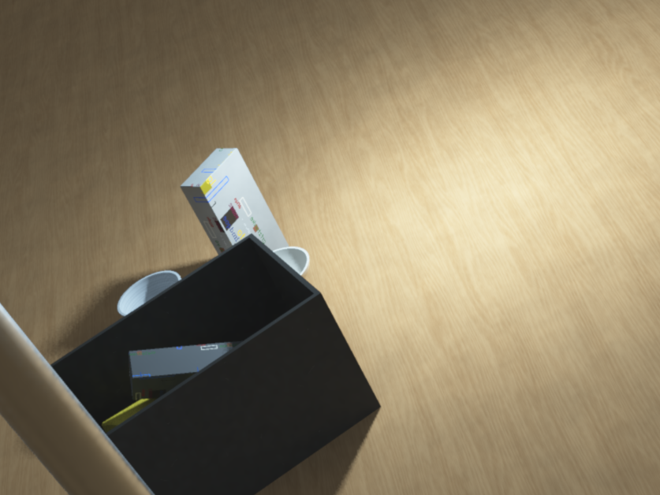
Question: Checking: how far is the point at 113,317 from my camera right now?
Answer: 2.13 m.

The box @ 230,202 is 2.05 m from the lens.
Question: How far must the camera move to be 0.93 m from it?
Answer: 1.12 m.

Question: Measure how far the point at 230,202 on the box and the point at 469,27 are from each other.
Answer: 0.63 m.

